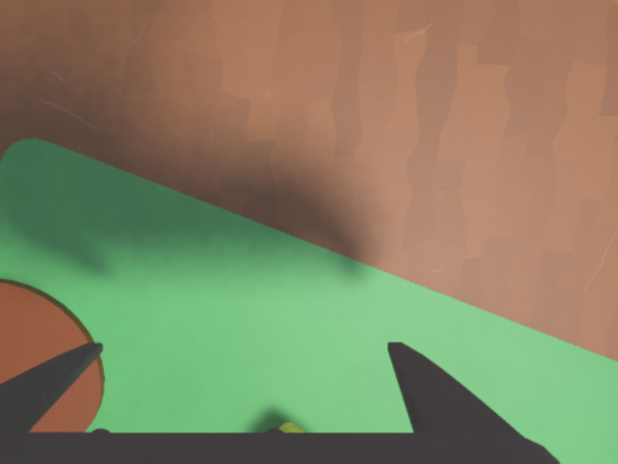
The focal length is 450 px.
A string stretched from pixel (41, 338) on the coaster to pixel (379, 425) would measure 156 mm.
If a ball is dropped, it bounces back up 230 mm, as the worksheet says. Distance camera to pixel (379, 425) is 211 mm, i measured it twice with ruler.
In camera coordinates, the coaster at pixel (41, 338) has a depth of 198 mm.
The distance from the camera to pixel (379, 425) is 211 mm.
